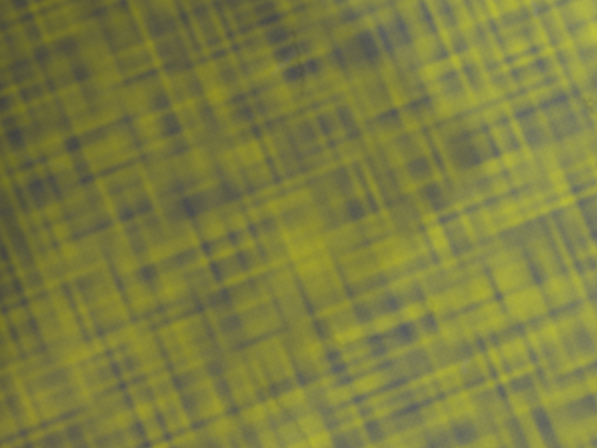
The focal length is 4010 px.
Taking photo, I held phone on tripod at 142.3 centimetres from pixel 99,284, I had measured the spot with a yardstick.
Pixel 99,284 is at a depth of 142.3 centimetres.
